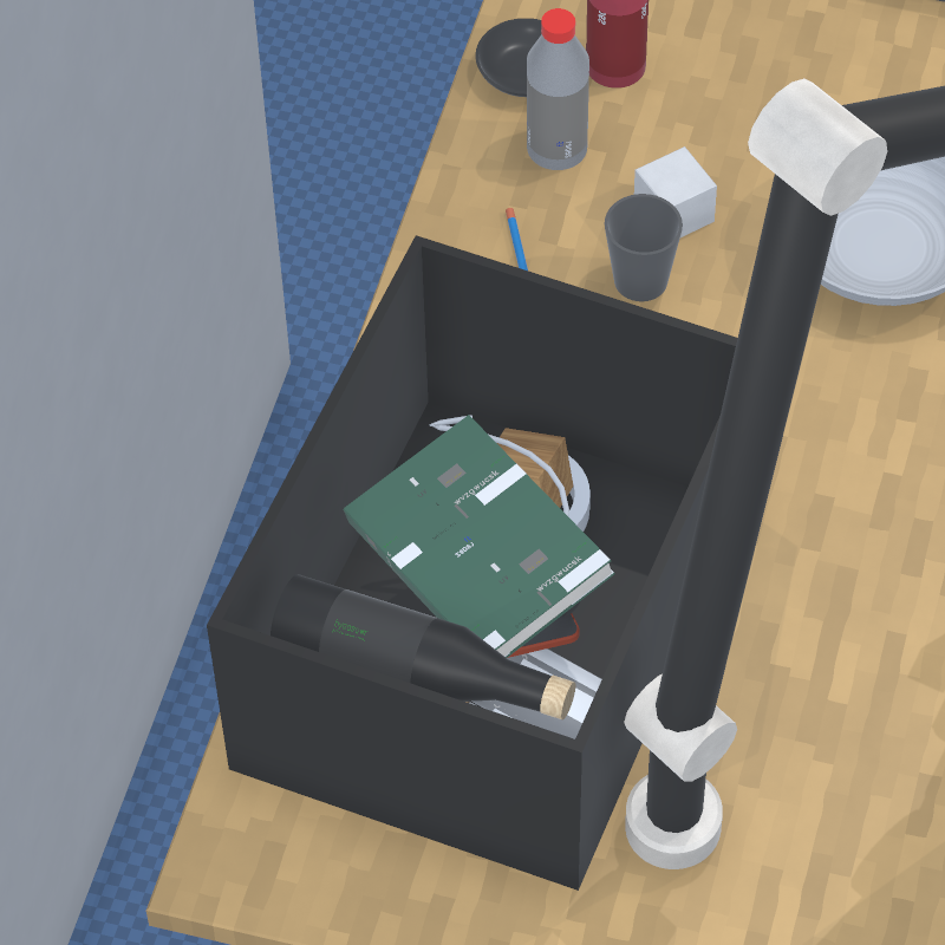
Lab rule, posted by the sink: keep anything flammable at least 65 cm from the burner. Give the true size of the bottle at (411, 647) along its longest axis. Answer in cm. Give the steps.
Distance ~ 246.0 cm
Endpoints: (279, 602), (571, 699)
Apparent span = sqrt((571 - 279)**2 + (699 - 602)**2) = 308 px
Focal length ~ 3270 px
Physical span = distance * apparent span / focal length = 246.0 * 308 / 3270 = 23.2 cm
